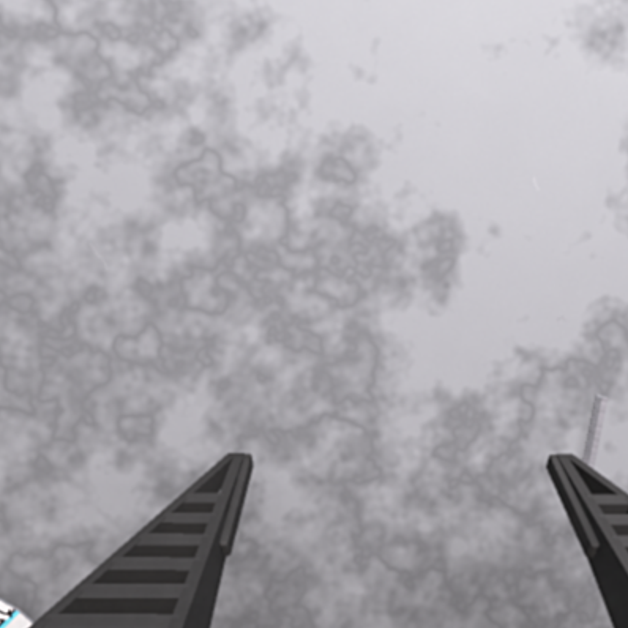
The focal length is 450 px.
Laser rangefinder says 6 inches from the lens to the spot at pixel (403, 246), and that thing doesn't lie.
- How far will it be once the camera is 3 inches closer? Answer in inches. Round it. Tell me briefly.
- That would be 3 inches.
